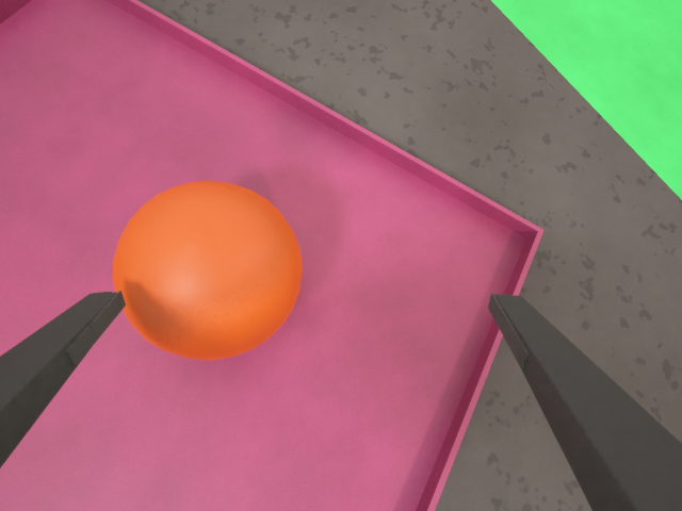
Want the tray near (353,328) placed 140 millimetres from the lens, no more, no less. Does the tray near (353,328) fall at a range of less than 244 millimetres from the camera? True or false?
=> True
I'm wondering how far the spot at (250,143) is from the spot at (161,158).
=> 45 millimetres
